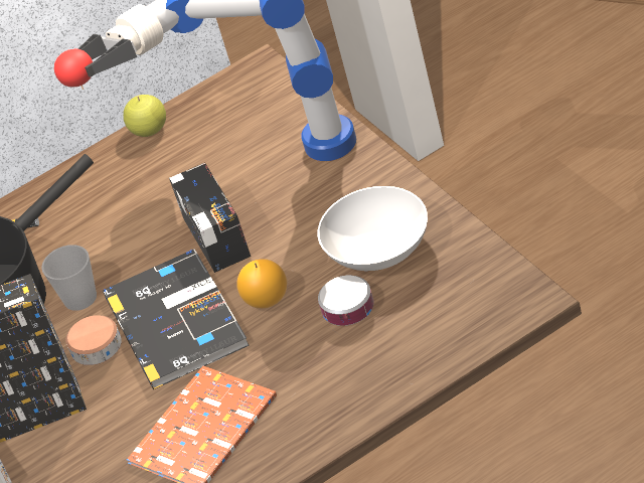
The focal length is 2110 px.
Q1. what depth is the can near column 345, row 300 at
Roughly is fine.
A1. The depth of the can near column 345, row 300 is 3.3m.

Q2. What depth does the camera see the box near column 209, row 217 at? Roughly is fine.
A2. The range from the camera to the box near column 209, row 217 is 3.4m.

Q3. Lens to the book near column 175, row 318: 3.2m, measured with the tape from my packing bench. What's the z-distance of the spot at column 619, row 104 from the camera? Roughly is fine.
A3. Along the camera's viewing axis, the spot at column 619, row 104 is 4.6m out.

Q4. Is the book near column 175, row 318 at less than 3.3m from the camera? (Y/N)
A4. Y.

